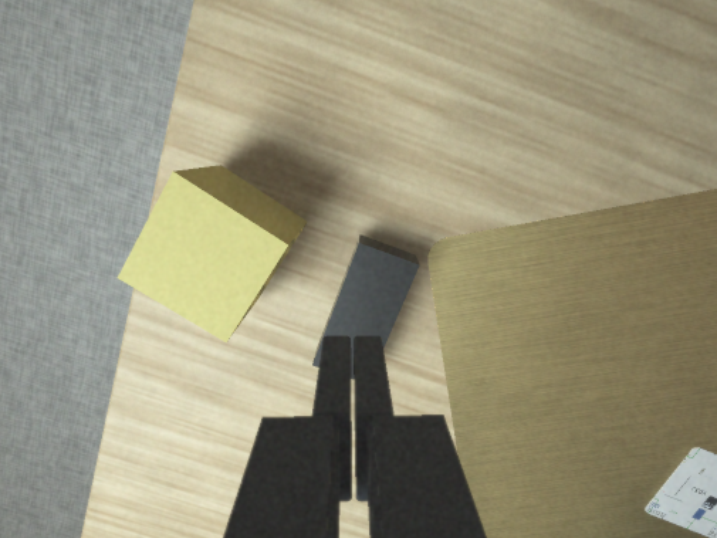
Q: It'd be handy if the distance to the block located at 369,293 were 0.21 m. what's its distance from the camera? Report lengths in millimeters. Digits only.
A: 208
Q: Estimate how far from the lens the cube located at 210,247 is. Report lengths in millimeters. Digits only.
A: 168
